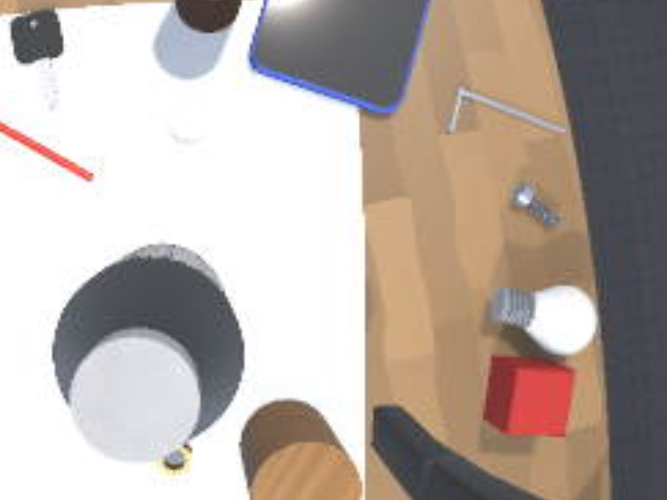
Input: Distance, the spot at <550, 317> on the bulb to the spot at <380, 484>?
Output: 11.9 centimetres.
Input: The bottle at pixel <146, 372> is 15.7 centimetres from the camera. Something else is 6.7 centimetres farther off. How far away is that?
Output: 22.4 centimetres.
